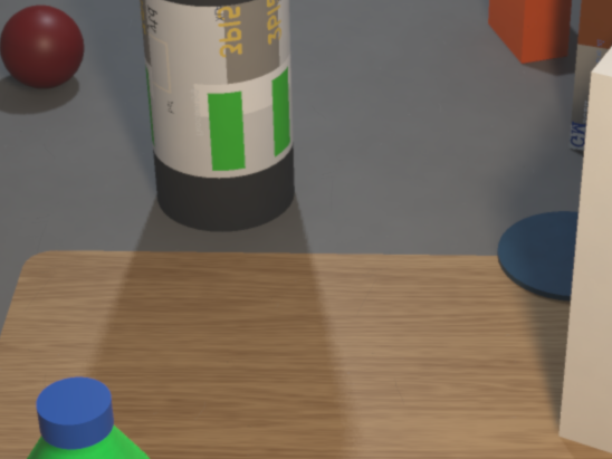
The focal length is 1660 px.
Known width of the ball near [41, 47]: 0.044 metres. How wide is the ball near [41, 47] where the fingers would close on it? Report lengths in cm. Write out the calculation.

Real span ~ 4.4 cm (given)
No estimate is needed, so the answer is 4.4 cm.
